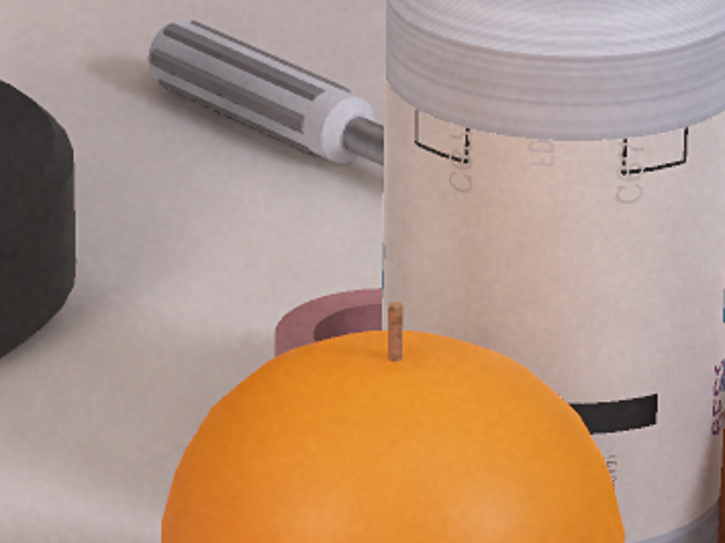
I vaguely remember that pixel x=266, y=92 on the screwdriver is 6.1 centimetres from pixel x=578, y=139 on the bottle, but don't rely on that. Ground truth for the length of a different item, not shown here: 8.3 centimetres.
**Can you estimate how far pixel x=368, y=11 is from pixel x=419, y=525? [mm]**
418

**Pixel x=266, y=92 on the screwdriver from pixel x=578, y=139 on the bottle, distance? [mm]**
262

